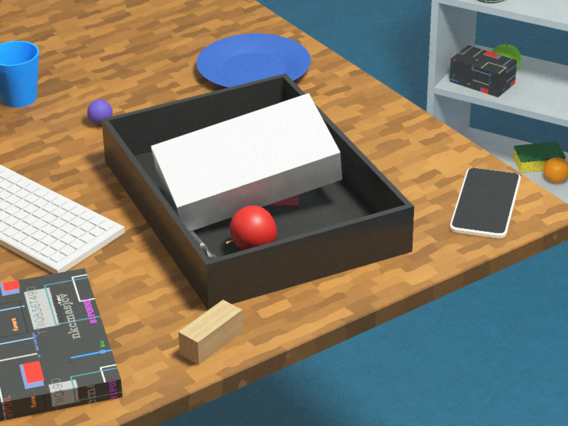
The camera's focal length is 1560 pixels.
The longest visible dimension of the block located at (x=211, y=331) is 0.1 metres.
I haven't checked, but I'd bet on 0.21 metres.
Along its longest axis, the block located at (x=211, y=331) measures 0.1 metres.
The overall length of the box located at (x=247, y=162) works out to 0.24 metres.
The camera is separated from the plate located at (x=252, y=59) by 2.57 metres.
